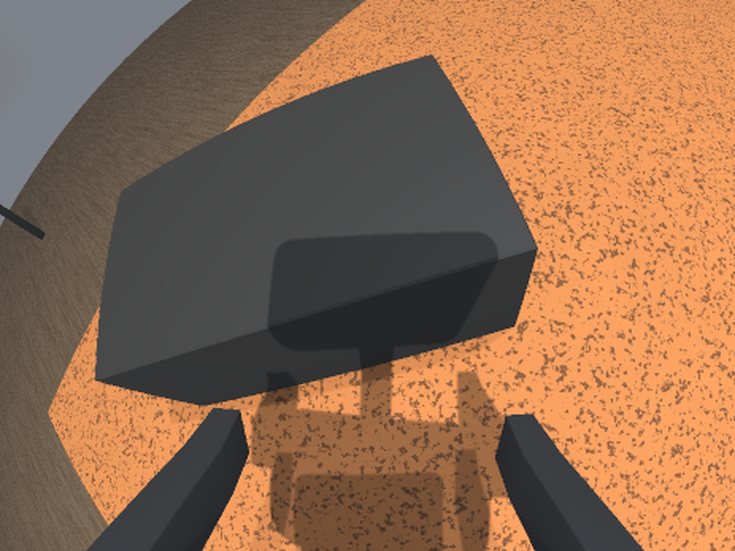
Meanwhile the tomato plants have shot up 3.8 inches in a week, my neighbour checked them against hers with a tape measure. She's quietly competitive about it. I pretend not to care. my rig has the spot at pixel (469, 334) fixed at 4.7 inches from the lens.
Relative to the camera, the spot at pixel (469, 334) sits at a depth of 4.7 inches.
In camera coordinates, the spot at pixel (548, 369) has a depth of 4.5 inches.
